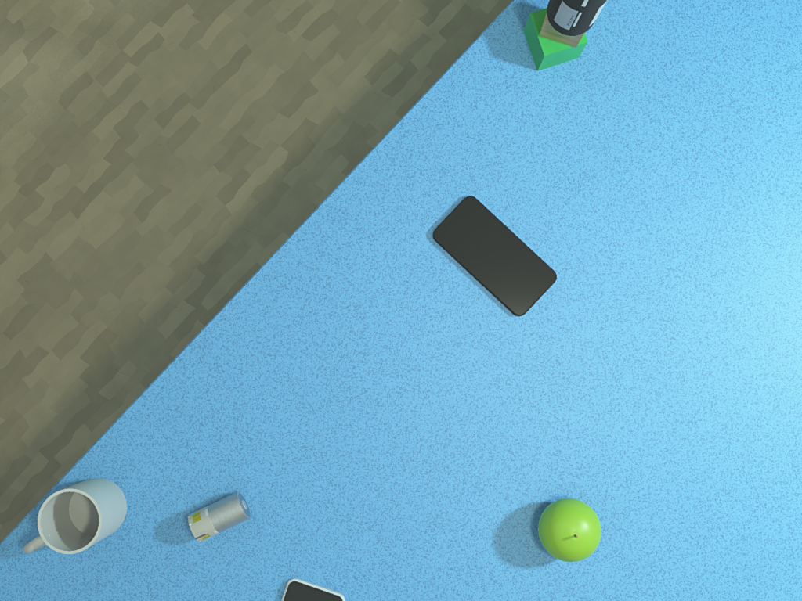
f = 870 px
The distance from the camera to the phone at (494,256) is 100 centimetres.
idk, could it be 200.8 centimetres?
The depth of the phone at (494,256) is 100 centimetres.
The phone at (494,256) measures 6.8 centimetres across.
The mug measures 6.9 centimetres across.
